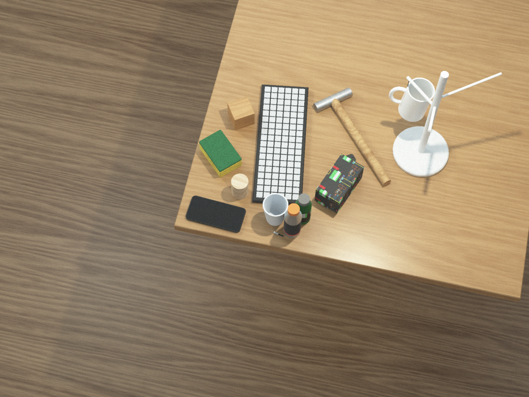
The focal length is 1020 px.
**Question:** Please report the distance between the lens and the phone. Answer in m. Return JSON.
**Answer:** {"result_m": 2.66}

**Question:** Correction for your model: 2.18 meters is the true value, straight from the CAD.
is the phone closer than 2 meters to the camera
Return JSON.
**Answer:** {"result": false}

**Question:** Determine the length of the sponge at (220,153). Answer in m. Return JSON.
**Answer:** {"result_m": 0.09}

